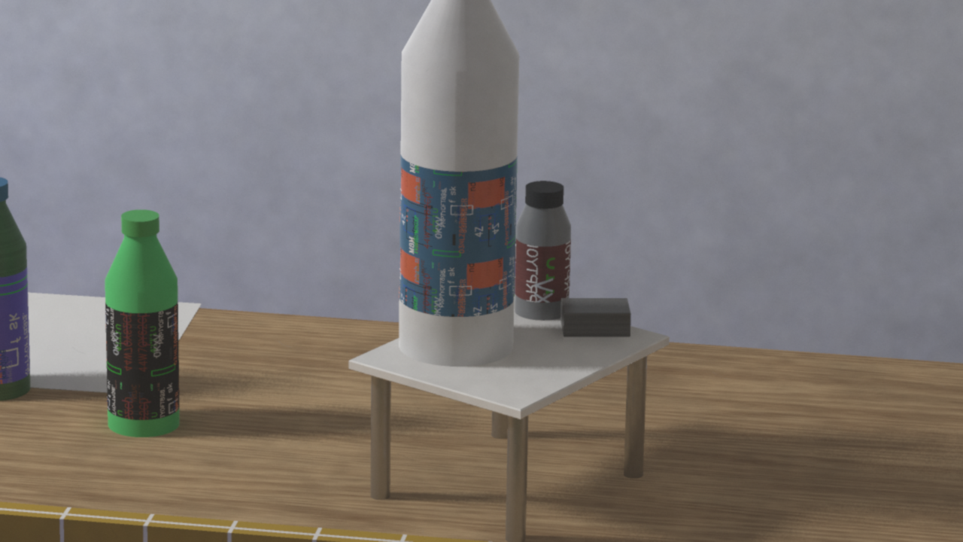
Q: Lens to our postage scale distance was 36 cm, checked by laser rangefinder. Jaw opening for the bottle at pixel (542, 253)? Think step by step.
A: Distance from the camera ≈ 271.5 cm
Edges: (515, 250), (570, 251)
Span in the image = √((570 - 515)² + (251 - 250)²) = 55 px
Focal length ≈ 3480 px
Actual span = distance from the camera · span in the image / focal length = 271.5 · 55 / 3480 = 4.3 cm
